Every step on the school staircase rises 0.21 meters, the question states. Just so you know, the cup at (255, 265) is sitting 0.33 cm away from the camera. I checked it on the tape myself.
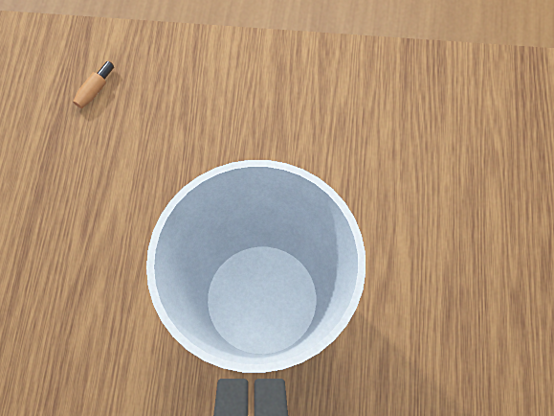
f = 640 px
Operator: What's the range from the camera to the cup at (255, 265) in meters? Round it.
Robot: 0.33 cm can't be right. It looks like about 0.33 meters.
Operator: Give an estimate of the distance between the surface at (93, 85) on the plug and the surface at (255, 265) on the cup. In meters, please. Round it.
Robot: about 0.14 meters
